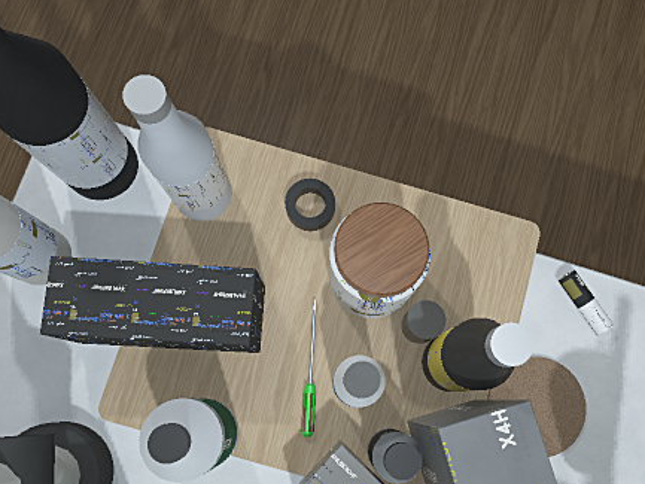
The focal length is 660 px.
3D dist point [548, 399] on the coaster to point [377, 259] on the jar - 255 mm
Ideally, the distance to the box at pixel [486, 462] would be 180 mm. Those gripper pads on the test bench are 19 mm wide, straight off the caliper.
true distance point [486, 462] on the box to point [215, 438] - 221 mm
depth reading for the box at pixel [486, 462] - 465 mm
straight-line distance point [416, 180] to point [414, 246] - 877 mm
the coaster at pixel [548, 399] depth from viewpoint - 658 mm
